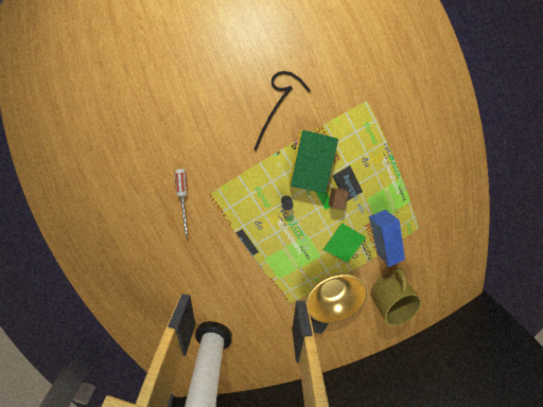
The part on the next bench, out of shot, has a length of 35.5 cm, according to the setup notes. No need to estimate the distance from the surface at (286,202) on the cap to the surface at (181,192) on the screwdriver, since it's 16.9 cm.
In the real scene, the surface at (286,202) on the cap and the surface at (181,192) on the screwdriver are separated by 16.9 cm, point to point.
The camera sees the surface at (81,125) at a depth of 34.4 cm.
